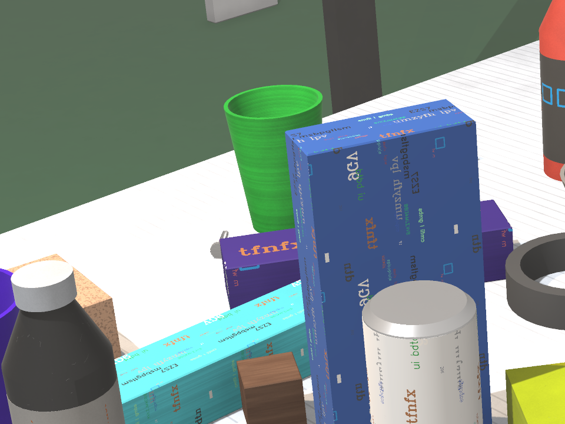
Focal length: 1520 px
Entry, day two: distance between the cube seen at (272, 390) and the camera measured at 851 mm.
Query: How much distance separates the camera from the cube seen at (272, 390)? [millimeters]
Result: The depth is 851 mm.
